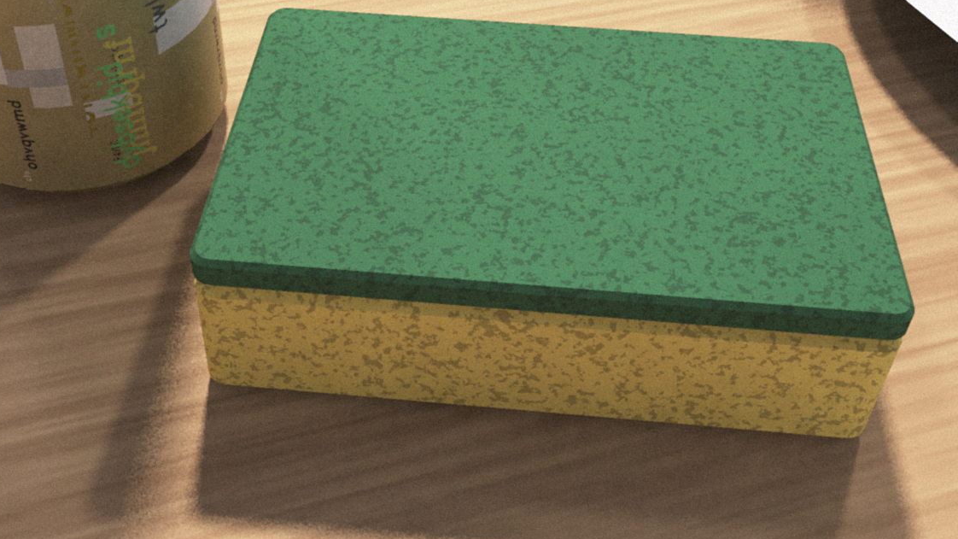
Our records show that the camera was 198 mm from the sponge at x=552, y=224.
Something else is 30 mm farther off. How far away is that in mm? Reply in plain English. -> It works out to 228 mm.
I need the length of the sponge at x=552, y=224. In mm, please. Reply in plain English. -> It's 113 mm long.
